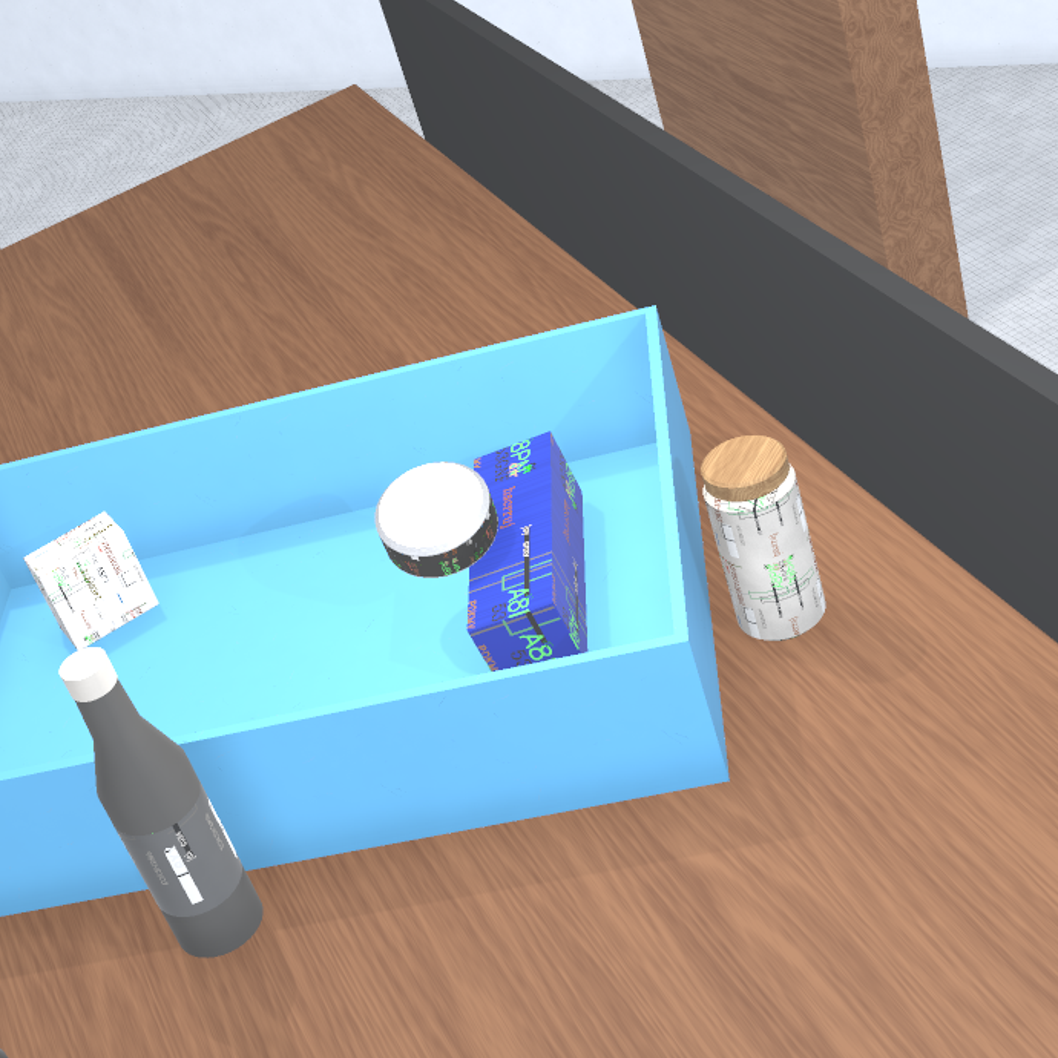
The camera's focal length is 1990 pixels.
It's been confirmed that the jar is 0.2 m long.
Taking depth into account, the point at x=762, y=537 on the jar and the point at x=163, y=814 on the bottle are 0.59 m apart.
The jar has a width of 0.08 m.
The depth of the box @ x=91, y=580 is 2.21 m.
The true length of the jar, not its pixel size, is 0.2 m.
